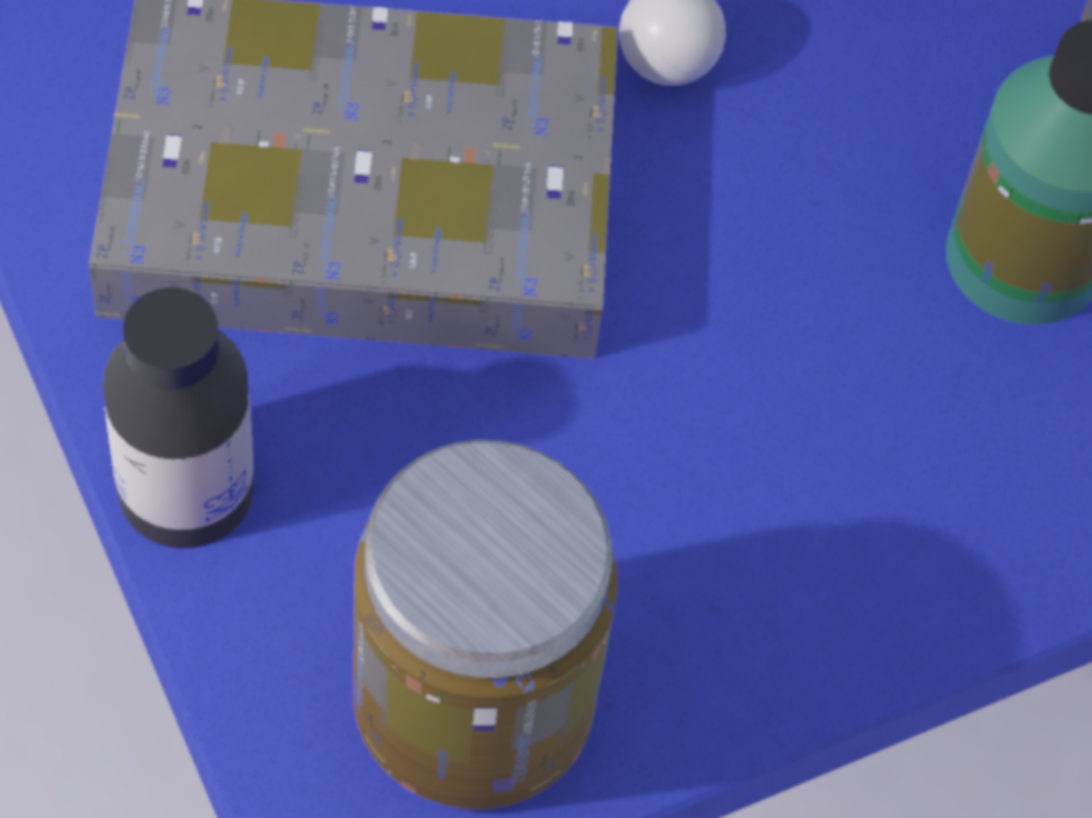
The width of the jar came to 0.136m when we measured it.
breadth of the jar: 0.136m
